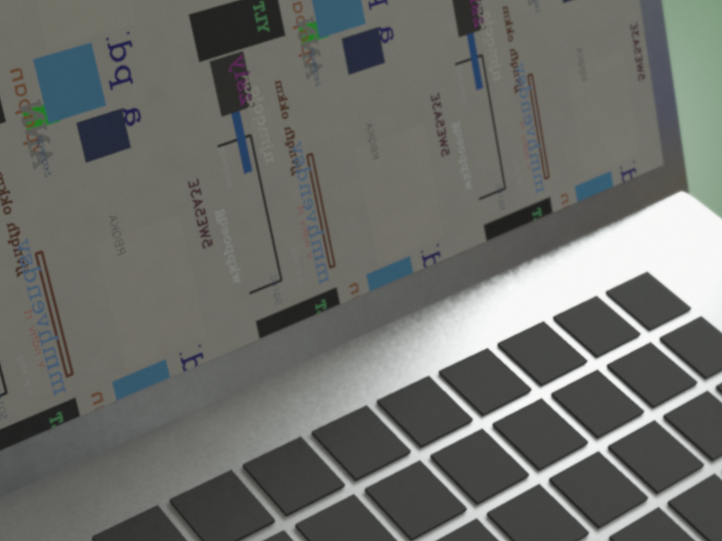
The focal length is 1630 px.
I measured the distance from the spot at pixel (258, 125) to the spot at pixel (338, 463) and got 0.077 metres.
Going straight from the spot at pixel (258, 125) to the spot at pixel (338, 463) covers 0.077 metres.
